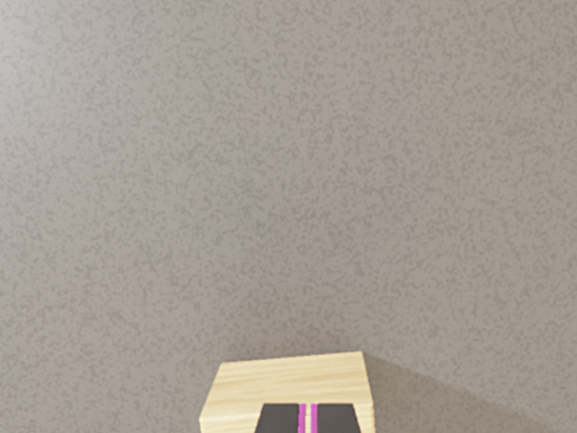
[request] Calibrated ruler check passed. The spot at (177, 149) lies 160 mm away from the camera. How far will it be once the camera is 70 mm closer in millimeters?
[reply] It works out to 90 mm.
